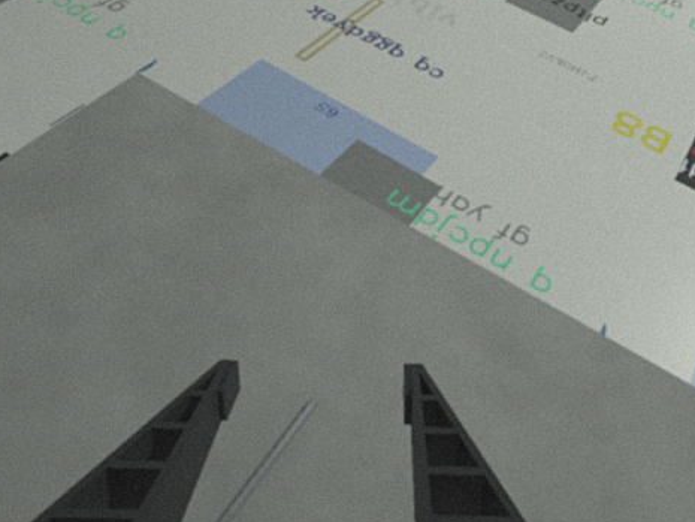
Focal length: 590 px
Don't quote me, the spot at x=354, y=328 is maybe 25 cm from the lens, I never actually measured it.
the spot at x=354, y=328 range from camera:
33 cm.
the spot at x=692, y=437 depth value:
30 cm.
